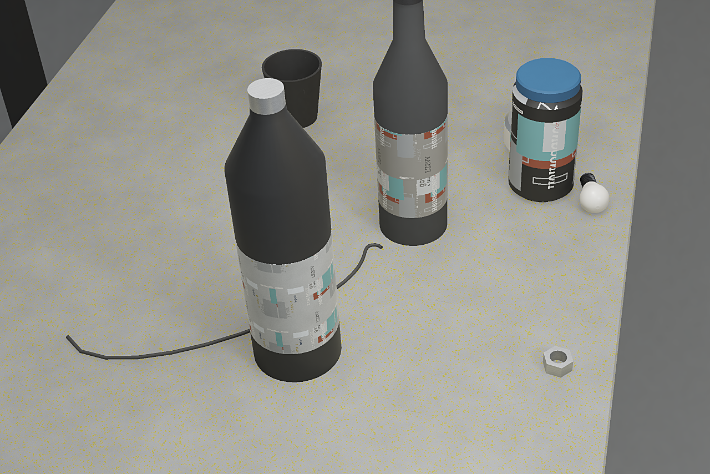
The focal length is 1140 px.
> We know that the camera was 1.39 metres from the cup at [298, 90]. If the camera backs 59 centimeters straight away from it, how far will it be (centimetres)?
198 centimeters
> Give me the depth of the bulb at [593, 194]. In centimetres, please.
126.4 centimeters
